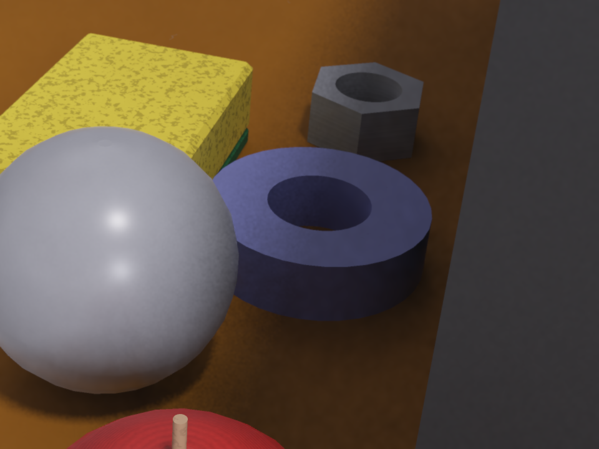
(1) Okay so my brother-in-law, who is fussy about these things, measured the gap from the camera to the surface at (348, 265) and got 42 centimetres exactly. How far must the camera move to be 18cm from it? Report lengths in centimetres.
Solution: Going by the figure you gave, it's 24cm.
